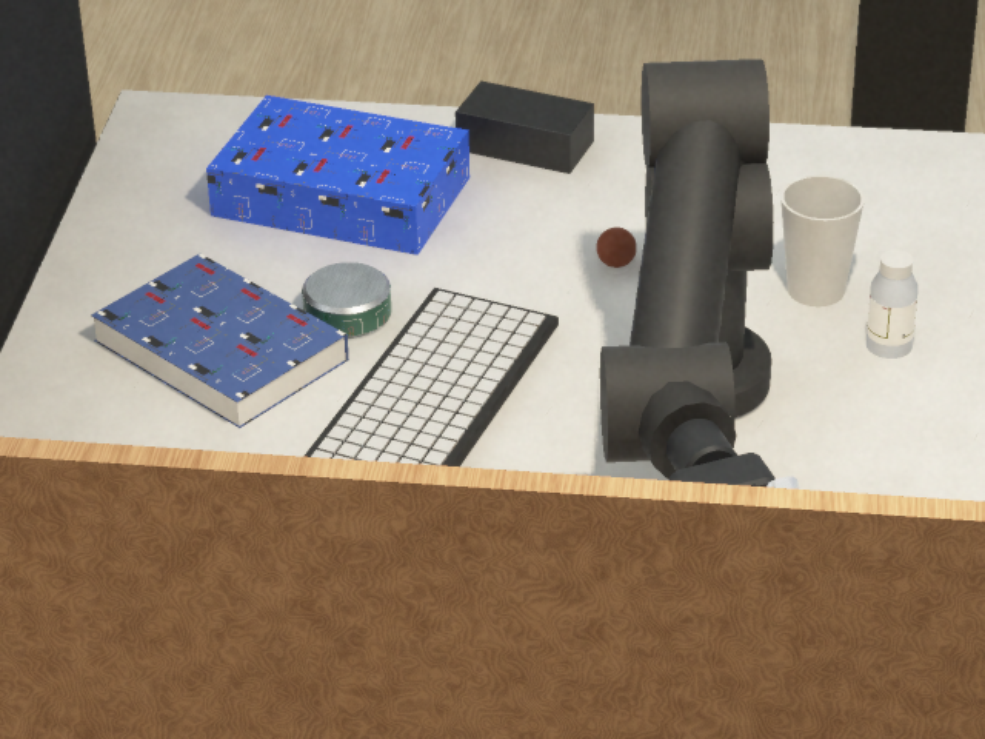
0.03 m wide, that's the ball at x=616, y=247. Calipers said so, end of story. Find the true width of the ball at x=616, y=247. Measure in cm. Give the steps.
True size = 3.0 cm (your figure)
No estimate is needed, so the answer is 3.0 cm.
